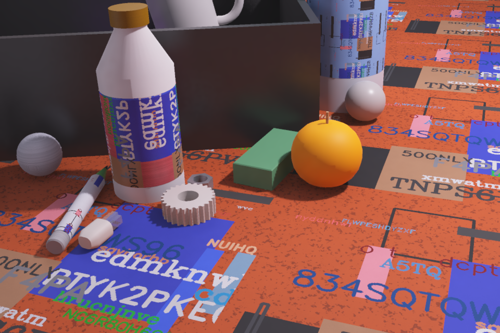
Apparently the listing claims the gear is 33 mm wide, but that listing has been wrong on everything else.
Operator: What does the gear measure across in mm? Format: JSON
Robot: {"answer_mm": 42}
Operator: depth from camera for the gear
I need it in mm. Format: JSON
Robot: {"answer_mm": 474}
